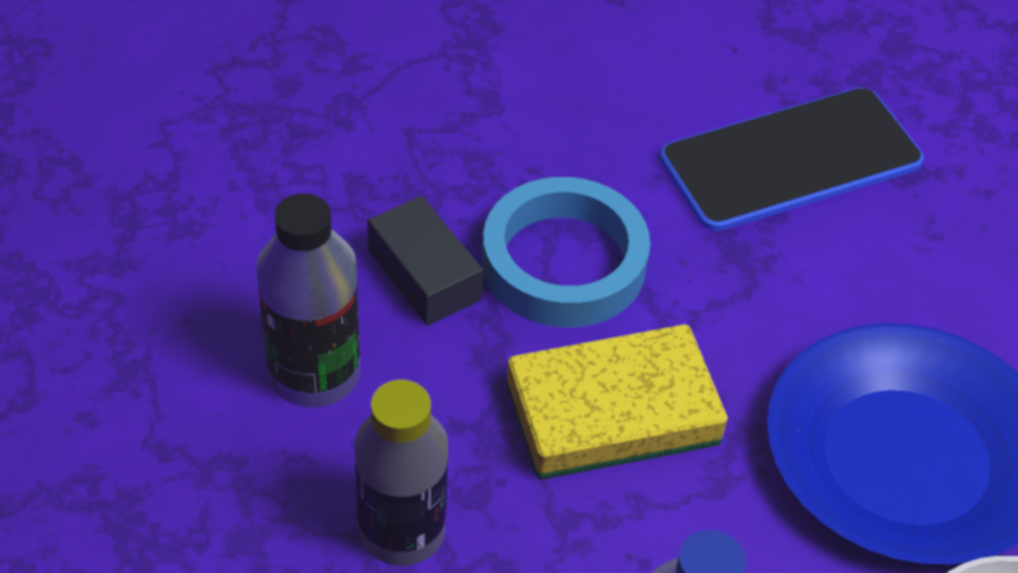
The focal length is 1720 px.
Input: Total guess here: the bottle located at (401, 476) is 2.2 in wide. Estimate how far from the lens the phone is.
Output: Around 43.8 in.
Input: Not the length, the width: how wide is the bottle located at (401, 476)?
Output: Around 1.9 in.
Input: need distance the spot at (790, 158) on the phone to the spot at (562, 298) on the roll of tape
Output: Around 7.9 in.
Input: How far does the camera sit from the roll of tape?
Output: Around 40.4 in.
